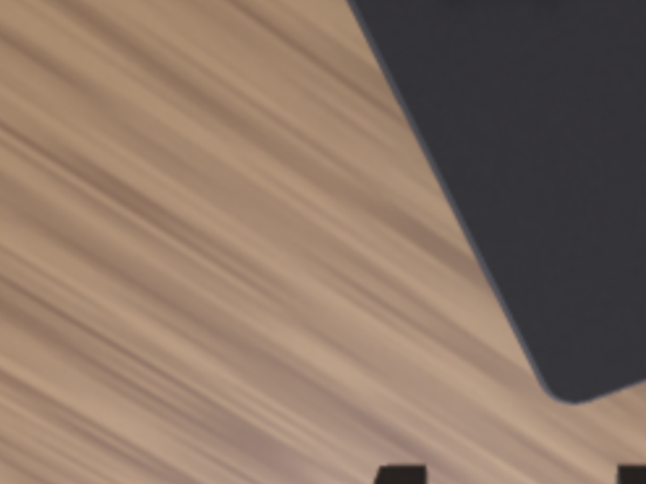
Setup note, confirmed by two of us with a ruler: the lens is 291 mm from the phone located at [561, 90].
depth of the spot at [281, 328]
345 mm
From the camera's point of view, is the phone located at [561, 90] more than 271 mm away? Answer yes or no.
Yes
